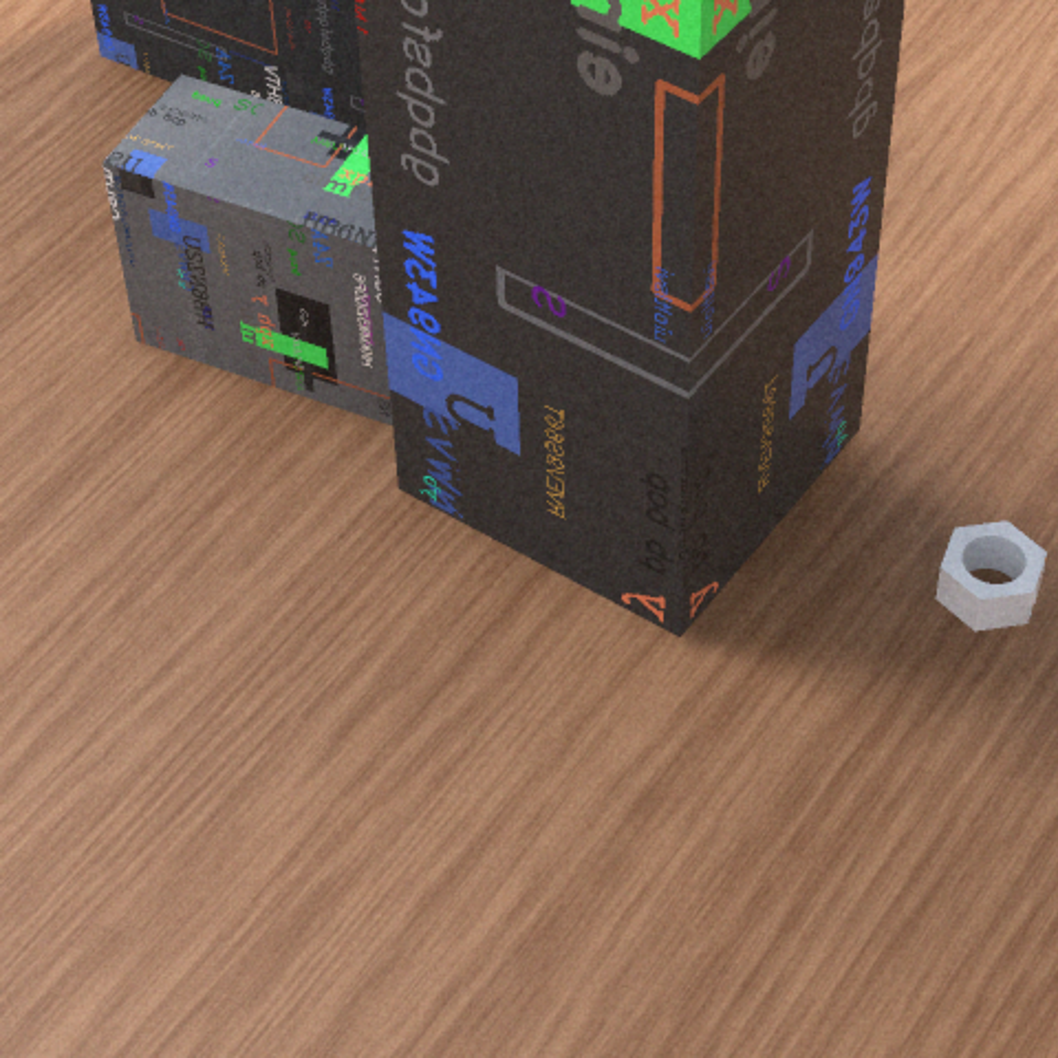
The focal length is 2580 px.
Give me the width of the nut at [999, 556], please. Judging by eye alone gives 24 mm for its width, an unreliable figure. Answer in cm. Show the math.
Distance from the camera ≈ 51.5 cm
Opposite edges: (945, 561), (1037, 590)
Size in pixels = √((1037 - 945)² + (590 - 561)²) = 96 px
True size = distance from the camera · size in pixels / focal length = 51.5 · 96 / 2580 = 1.9 cm
